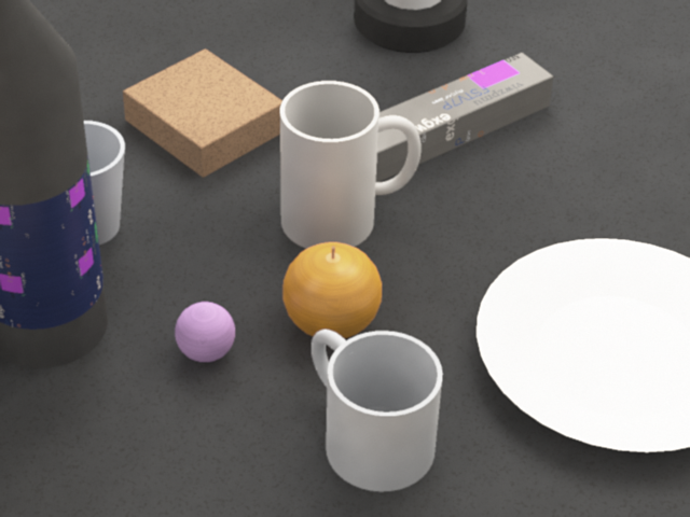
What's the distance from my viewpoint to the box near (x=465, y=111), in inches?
49.2 in
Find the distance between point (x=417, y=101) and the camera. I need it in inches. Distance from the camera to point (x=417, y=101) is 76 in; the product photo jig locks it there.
76 in
